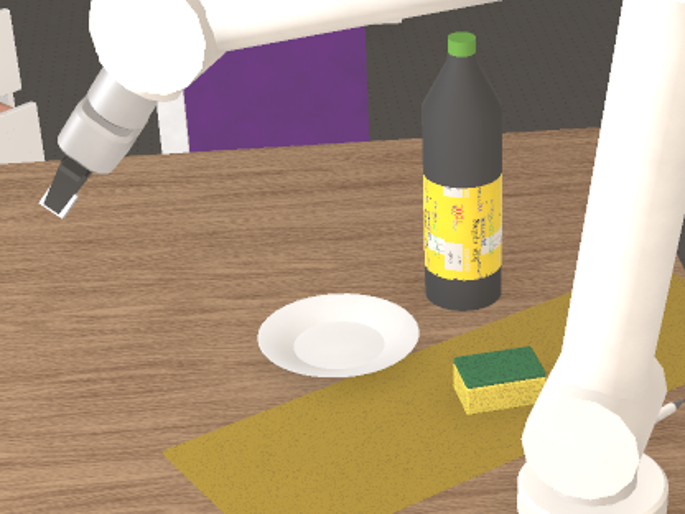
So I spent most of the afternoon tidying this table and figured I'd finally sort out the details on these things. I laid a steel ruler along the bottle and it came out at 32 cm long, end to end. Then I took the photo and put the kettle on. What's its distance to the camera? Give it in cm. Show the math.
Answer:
Actual size = 32.0 cm, as given
Endpoints: (461, 32), (461, 310)
Apparent size = 310 - 32 = 278 px
Focal length ≈ 1750 px
Depth = focal length * actual size / apparent size = 1750 * 32.0 / 278 = 201.4 cm
